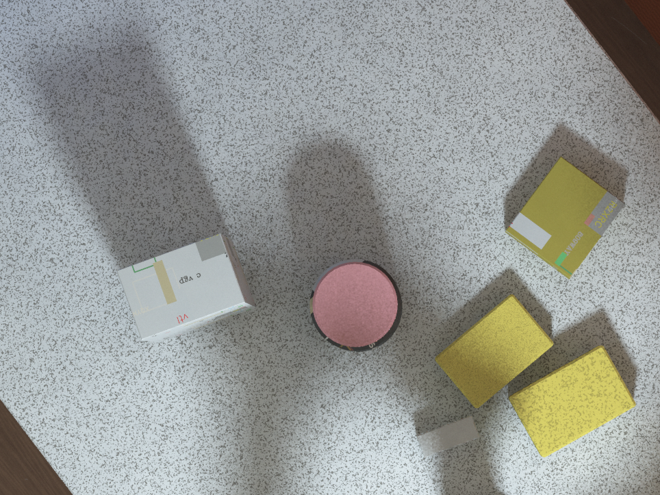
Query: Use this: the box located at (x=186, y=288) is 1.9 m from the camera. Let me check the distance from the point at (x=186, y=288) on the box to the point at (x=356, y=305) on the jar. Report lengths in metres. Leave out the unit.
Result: 0.1
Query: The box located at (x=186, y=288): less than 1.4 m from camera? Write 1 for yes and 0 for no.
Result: 0
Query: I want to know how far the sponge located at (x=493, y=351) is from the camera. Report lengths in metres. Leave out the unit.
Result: 2
